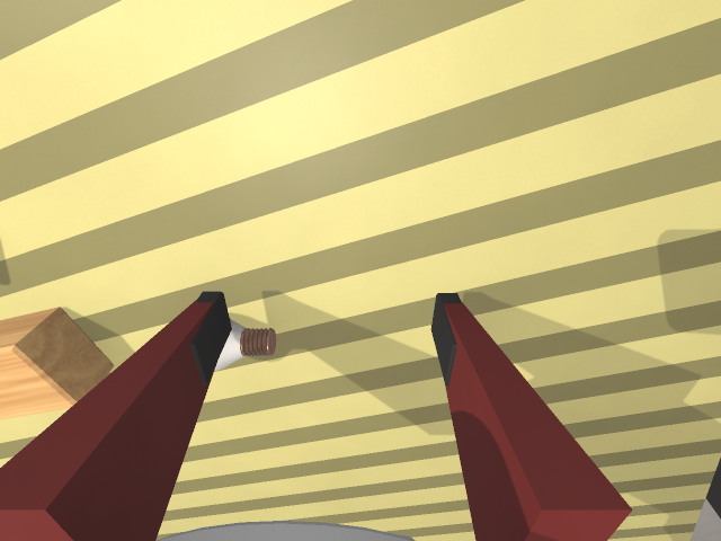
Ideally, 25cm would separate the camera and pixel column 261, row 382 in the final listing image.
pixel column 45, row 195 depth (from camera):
13.3cm.
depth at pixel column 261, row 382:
18.7cm.
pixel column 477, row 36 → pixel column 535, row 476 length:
11cm.
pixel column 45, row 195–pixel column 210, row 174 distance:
6.5cm.
